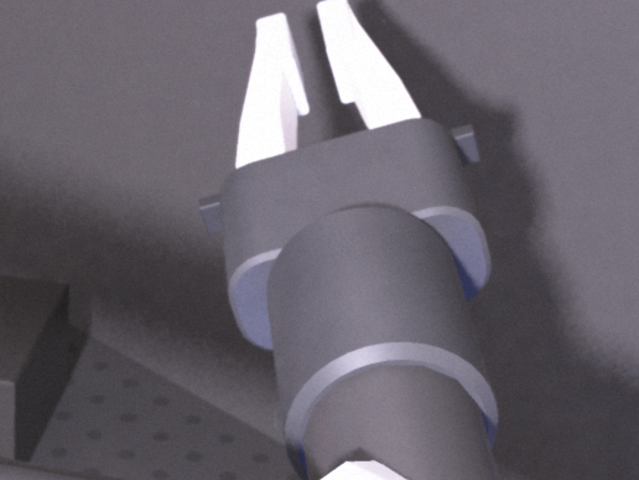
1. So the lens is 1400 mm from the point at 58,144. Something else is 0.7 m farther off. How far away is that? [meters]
2.1 m
